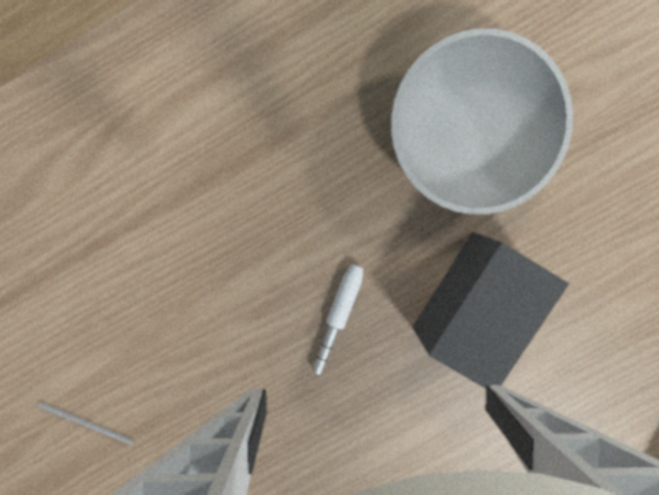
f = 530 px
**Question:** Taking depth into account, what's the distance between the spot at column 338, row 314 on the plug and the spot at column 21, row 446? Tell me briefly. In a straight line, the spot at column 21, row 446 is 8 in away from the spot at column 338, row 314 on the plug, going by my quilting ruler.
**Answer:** From what you told me, 8 in.

